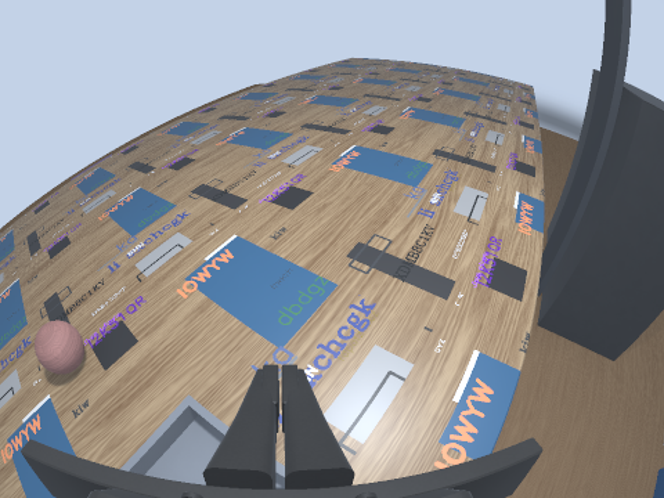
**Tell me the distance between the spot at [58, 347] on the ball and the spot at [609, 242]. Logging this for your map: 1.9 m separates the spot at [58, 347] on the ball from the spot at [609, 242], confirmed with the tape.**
The answer is 1.9 m.

